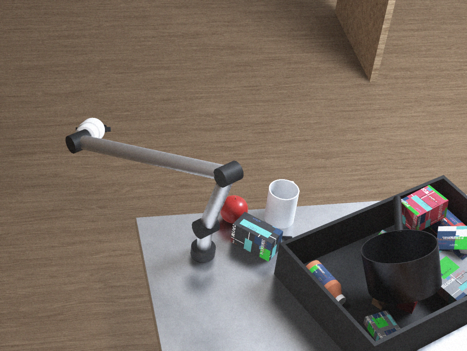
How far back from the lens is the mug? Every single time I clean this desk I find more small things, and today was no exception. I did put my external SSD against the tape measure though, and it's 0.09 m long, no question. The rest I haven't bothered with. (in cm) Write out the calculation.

True size: about 14.2 cm
Edges: (277, 228), (285, 179)
Size in the image = sqrt((285 - 277)^2 + (228 - 179)^2) = 50 px
Focal length: about 1020 px
Depth = focal length * true size / size in the image = 1020 * 14.2 / 50 = 289.7 cm
